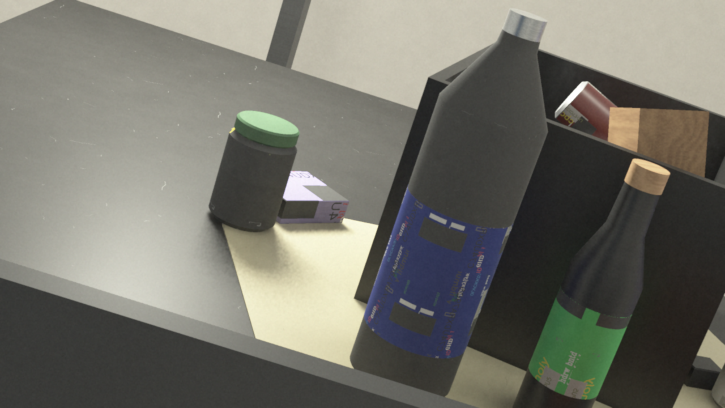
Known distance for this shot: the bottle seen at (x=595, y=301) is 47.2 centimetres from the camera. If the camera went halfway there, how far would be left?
23.6 centimetres.
